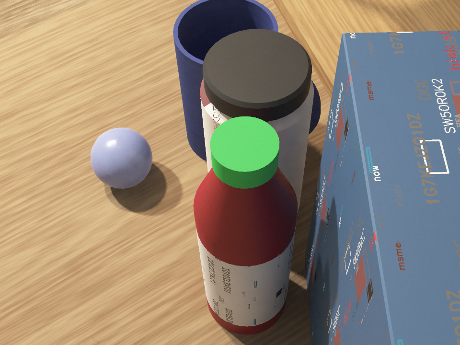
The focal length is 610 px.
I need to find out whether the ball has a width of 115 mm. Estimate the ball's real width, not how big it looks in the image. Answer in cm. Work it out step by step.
Depth ≈ 42.7 cm
Opposite edges: (92, 167), (150, 148)
Size in pixels = sqrt((150 - 92)^2 + (167 - 148)^2) = 61 px
Actual size = depth * size in pixels / focal length = 42.7 * 61 / 610 = 4.3 cm
